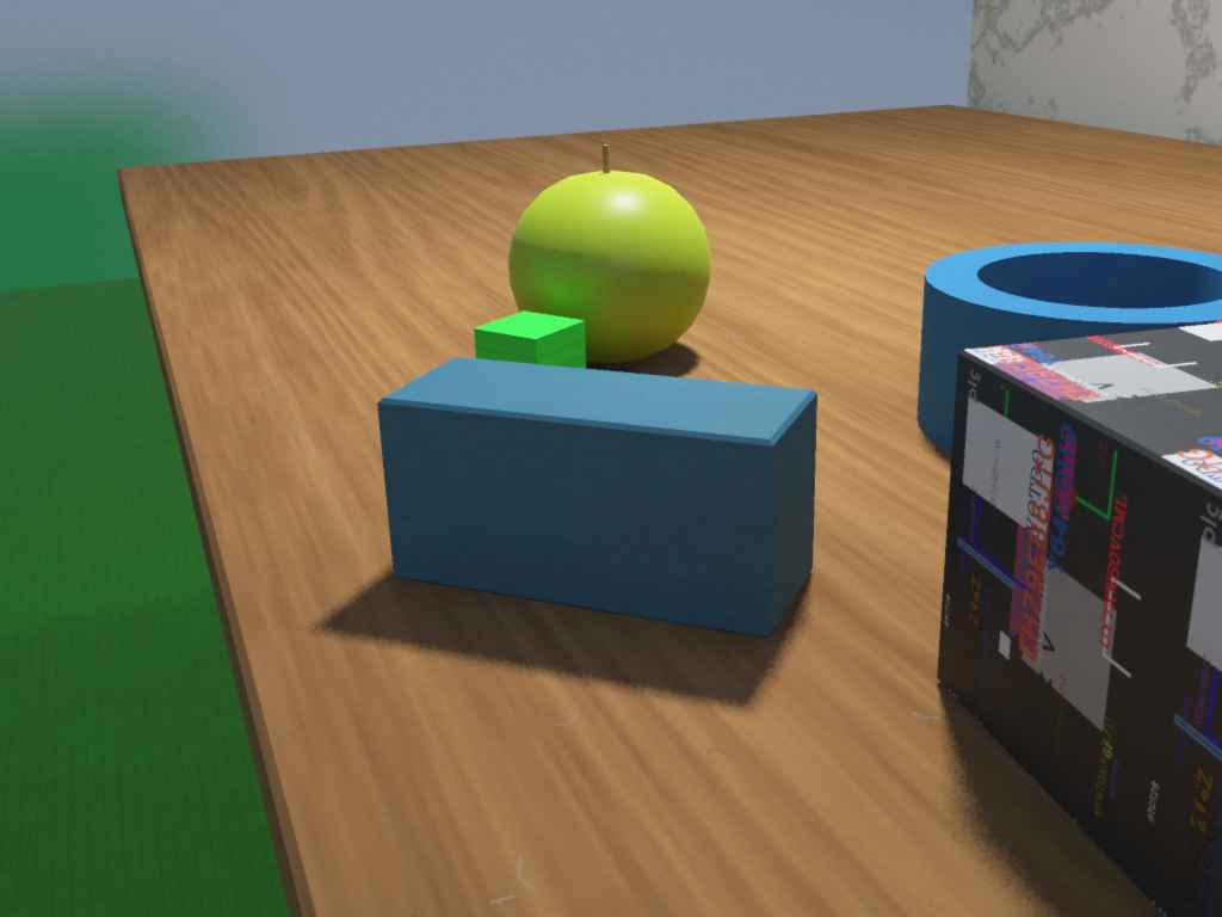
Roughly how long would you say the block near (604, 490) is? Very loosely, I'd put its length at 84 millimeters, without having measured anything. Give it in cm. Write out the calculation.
Depth ≈ 32.2 cm
Edge pixels: (385, 476), (813, 516)
Apparent span = √((813 - 385)² + (516 - 476)²) = 430 px
Focal length ≈ 1340 px
Physical span = depth · apparent span / focal length = 32.2 · 430 / 1340 = 10.3 cm
